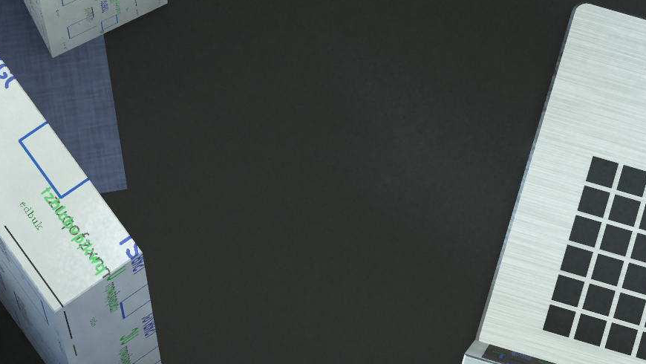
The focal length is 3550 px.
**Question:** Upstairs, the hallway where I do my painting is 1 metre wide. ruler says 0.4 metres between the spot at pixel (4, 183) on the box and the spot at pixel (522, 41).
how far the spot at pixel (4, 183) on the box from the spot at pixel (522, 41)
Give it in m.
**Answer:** 0.4 metres.

